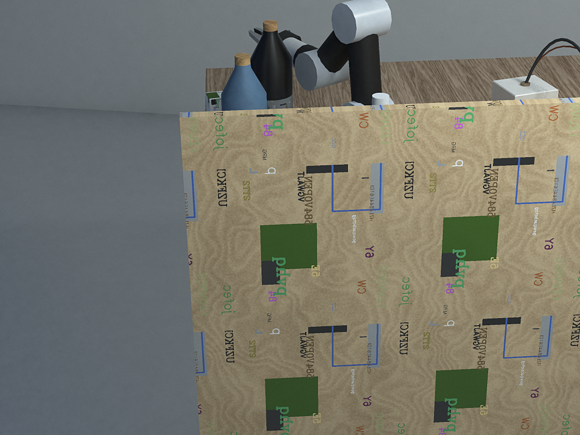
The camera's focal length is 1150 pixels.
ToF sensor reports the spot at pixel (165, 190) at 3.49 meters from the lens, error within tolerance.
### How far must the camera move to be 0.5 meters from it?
2.99 meters.

